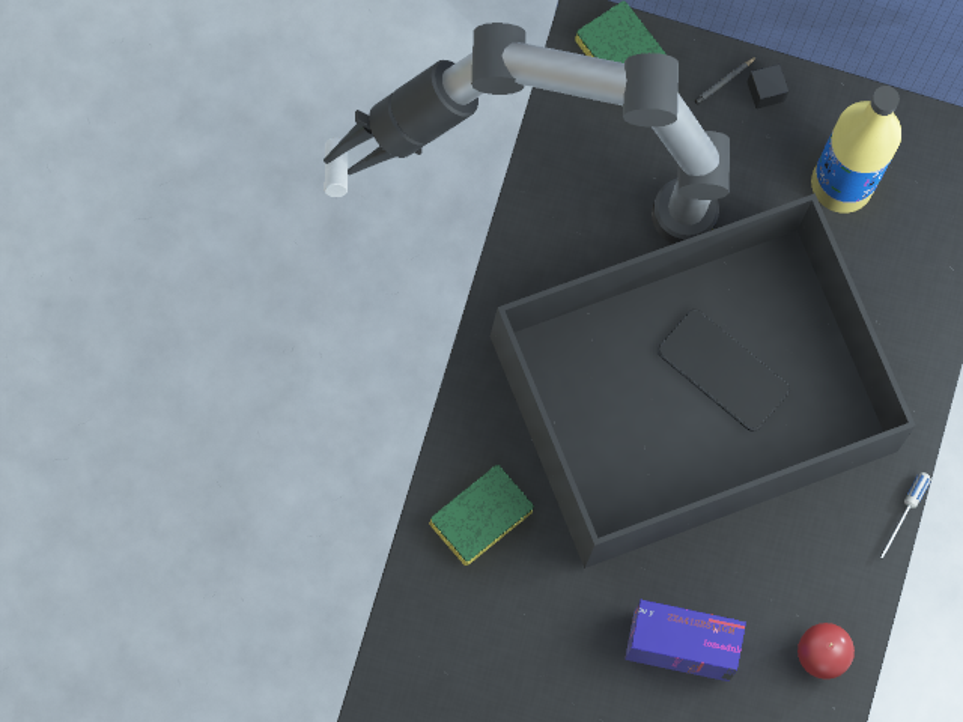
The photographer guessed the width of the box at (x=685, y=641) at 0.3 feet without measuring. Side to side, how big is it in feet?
roughly 0.2 feet
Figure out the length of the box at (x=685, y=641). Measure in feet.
roughly 0.4 feet
